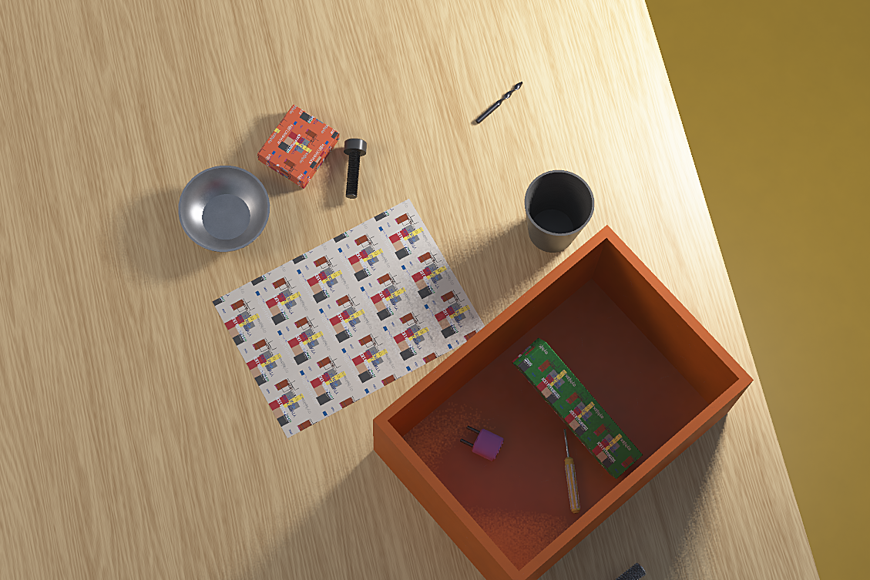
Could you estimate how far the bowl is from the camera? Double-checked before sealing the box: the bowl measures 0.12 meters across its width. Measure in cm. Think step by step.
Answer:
Actual span ≈ 12.0 cm (given)
Edge pixels: (178, 208), (269, 208)
Span in the image = 269 − 178 = 91 px
Focal length ≈ 1830 px
Depth = focal length × actual span ÷ span in the image = 1830 × 12.0 ÷ 91 = 241.3 cm
